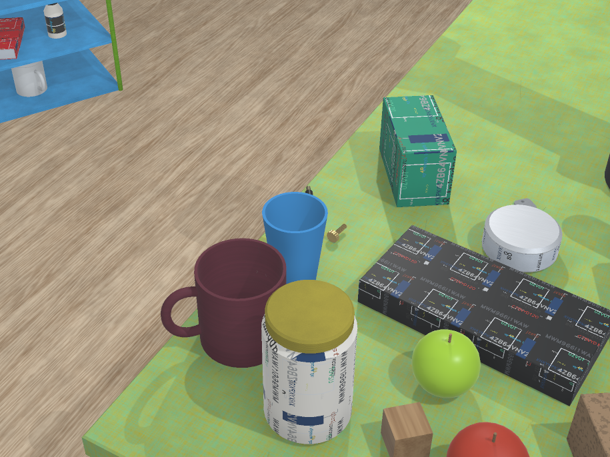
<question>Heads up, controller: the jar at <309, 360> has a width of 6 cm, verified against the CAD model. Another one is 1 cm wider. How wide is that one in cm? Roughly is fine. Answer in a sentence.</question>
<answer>Going by the figure you gave, it's 7 cm.</answer>
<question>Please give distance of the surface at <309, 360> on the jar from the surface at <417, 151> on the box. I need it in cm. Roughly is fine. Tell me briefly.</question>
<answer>29 cm</answer>
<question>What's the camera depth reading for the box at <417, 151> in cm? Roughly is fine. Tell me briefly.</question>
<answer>Depth: 77 cm.</answer>
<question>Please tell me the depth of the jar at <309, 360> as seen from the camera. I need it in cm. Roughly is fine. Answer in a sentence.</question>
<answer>That's 54 cm.</answer>
